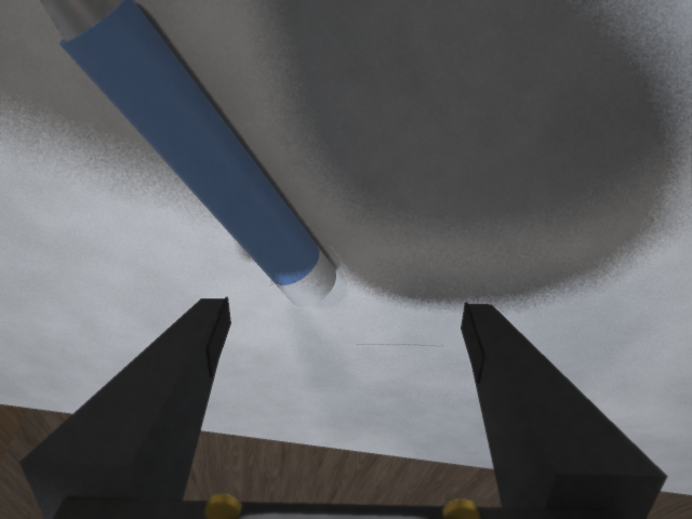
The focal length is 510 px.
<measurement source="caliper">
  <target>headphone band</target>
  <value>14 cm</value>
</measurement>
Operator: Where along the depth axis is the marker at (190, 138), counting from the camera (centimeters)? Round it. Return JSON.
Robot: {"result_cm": 13}
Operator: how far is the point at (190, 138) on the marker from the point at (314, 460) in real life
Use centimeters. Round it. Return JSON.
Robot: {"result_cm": 216}
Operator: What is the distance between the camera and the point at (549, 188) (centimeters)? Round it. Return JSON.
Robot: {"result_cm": 15}
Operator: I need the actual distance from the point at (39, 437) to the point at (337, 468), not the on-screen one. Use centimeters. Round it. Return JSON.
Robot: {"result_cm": 126}
